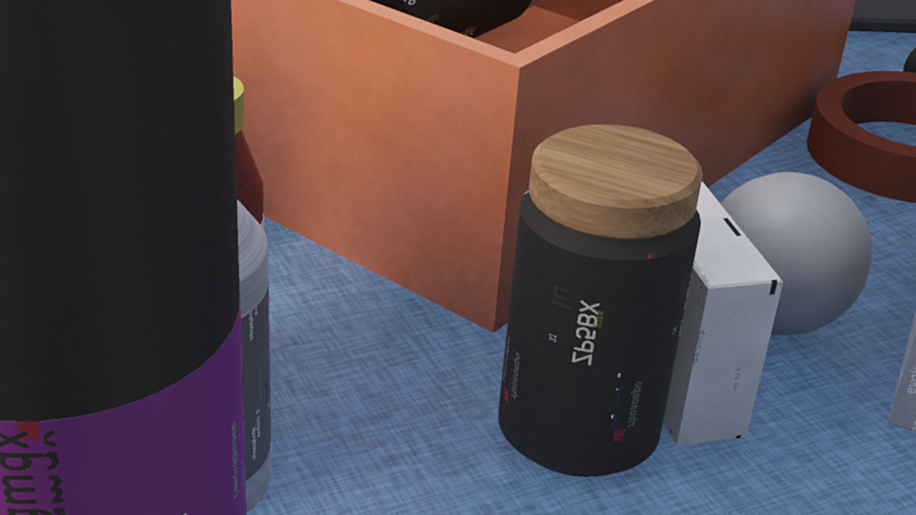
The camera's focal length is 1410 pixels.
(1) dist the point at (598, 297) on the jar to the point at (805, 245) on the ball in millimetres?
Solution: 129 millimetres
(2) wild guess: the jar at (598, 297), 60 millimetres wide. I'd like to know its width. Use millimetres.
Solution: 58 millimetres
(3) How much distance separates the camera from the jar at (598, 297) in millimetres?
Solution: 462 millimetres
